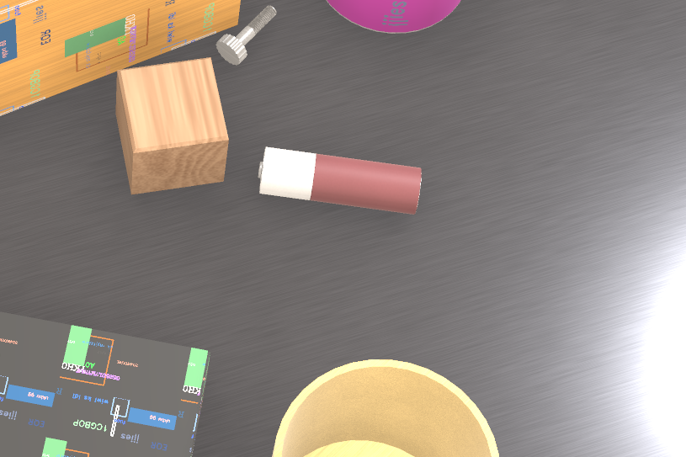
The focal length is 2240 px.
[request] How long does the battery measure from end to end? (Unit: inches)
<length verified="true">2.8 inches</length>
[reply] The true length of the battery, not its pixel size, is 2.8 inches.
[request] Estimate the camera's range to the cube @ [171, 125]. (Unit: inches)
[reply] The distance from the camera to the cube @ [171, 125] is 38.3 inches.
